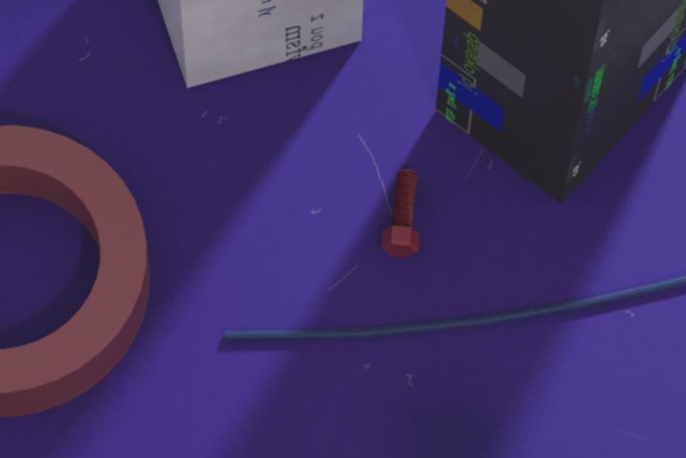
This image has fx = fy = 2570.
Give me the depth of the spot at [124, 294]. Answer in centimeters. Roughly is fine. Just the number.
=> 95
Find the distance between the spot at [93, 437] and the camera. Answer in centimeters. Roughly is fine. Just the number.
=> 95
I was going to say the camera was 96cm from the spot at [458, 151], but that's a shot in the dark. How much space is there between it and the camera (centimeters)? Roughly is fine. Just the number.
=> 101
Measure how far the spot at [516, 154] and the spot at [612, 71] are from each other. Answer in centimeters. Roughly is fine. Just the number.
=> 7
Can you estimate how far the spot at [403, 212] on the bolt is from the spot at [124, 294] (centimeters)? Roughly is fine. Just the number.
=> 11
